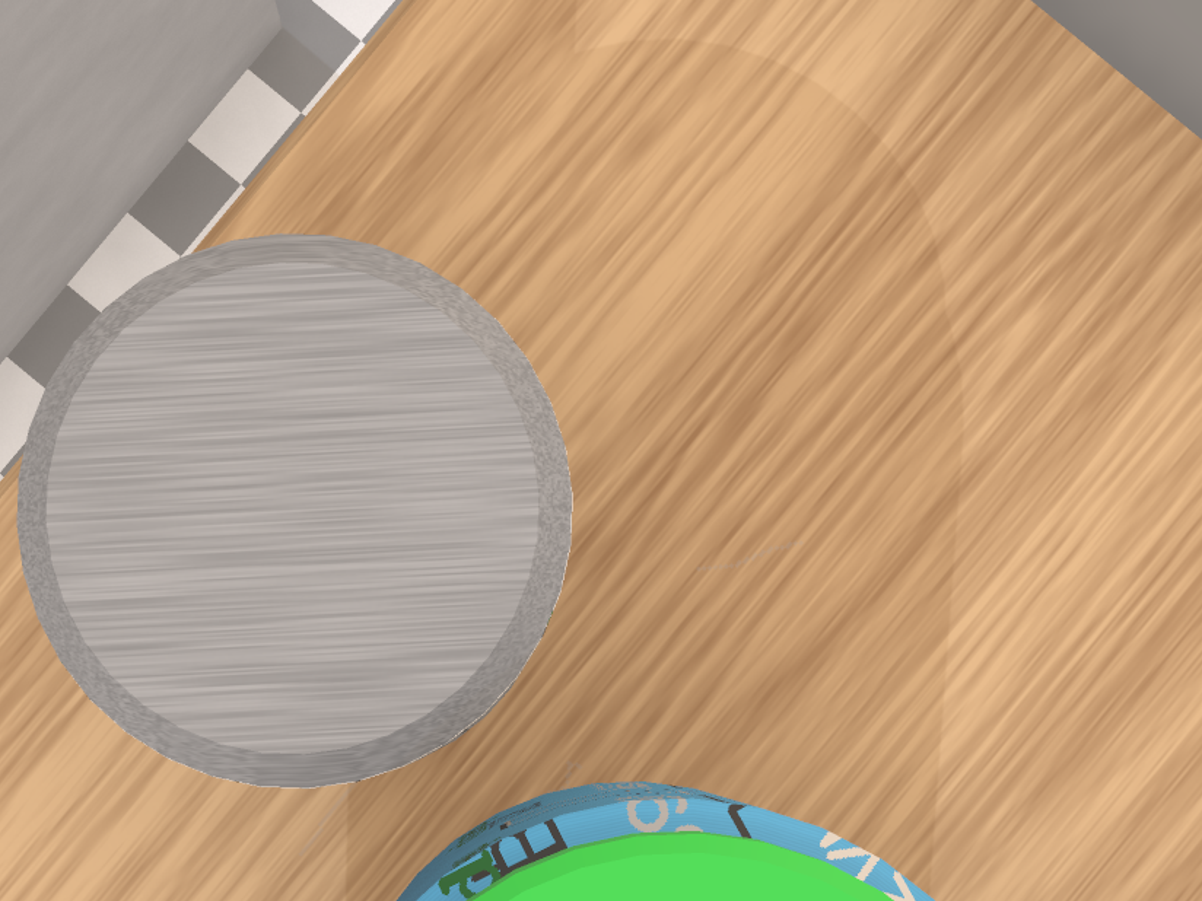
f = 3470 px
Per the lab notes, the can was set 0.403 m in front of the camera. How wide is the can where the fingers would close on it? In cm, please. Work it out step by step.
Depth = 40.3 cm (as stated)
Edge pixels: (21, 550), (568, 471)
Apparent span = √((568 - 21)² + (550 - 471)²) = 553 px
Real span = depth · apparent span / focal length = 40.3 · 553 / 3470 = 6.4 cm
